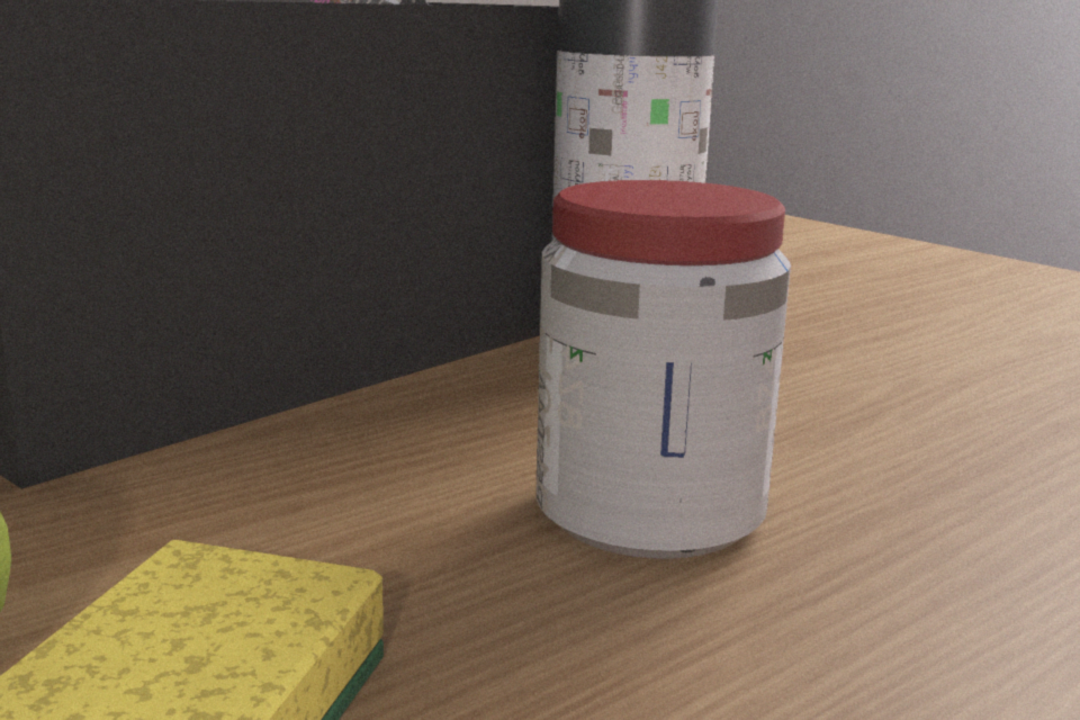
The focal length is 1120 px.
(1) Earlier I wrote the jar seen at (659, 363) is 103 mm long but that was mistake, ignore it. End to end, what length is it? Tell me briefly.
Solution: It's 128 mm long.
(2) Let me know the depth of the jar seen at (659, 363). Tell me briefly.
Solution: It's 341 mm away.
